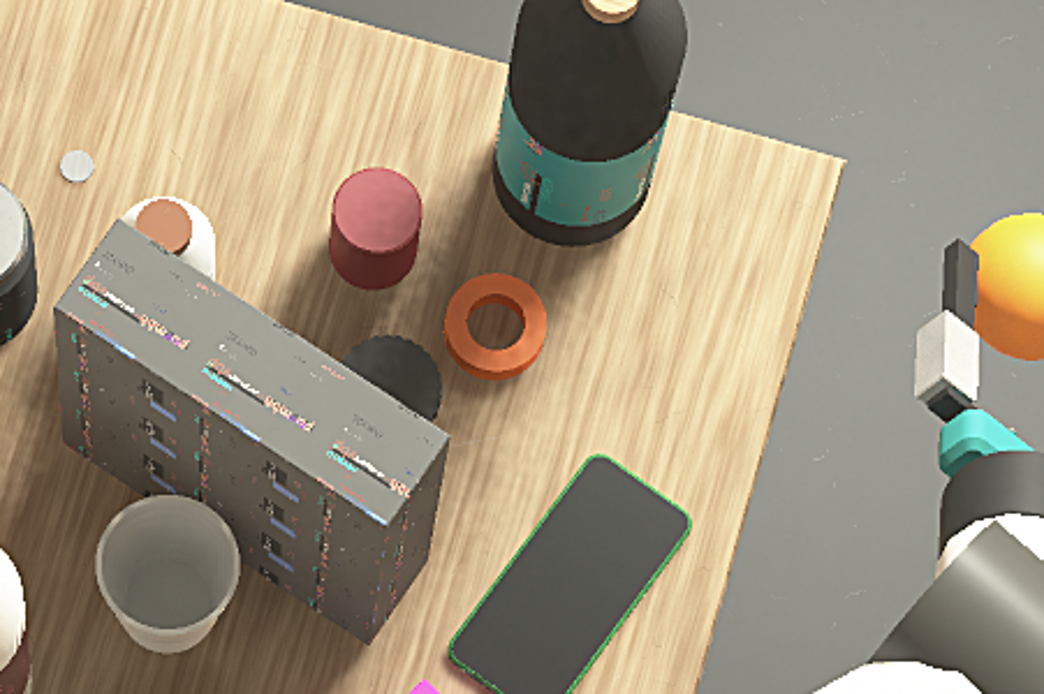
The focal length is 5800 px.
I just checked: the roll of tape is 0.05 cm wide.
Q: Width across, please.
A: 0.05 cm can't be right. It looks like about 0.05 meters.
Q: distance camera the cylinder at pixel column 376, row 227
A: about 3.11 meters
